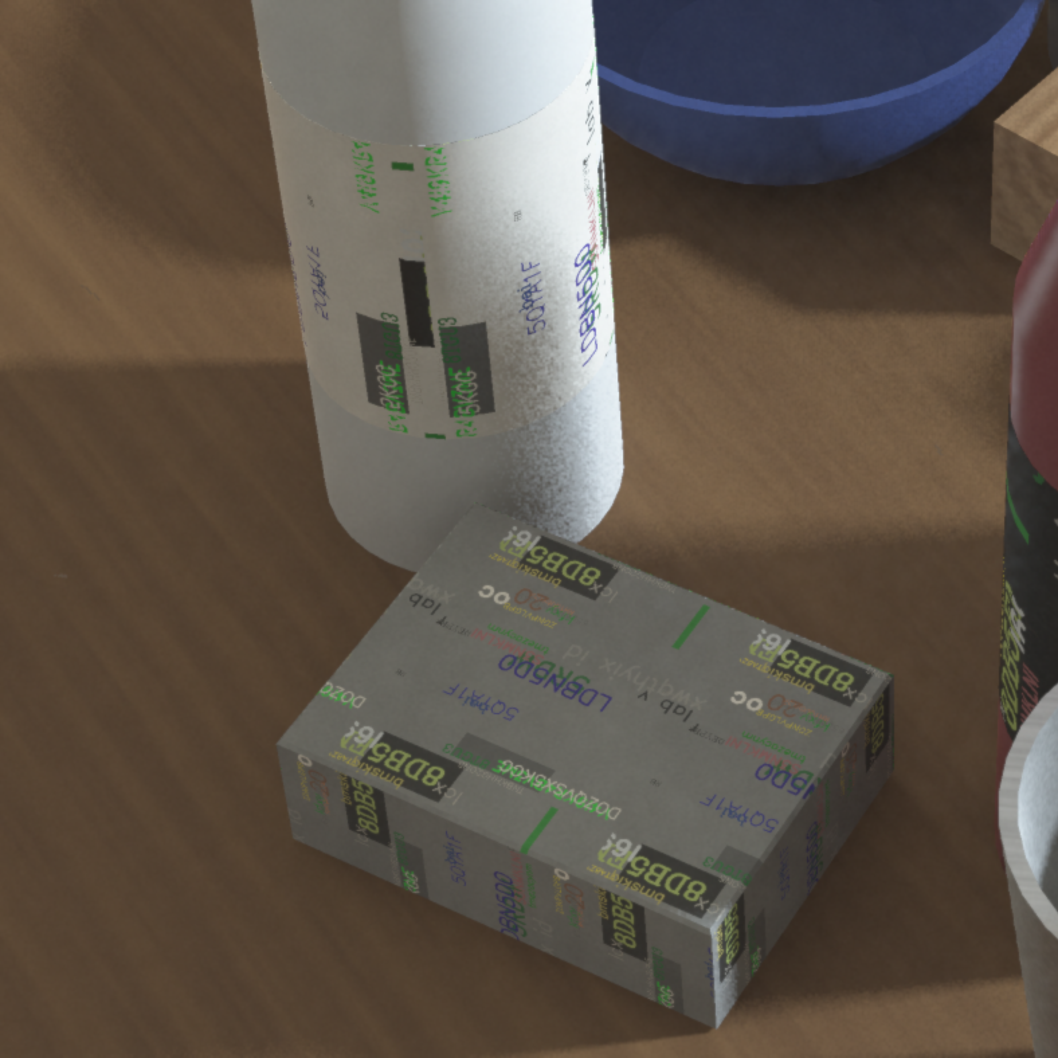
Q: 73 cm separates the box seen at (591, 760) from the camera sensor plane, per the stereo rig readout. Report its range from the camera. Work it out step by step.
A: Depth ≈ 73.0 cm (given)
Answer: 73.0 cm
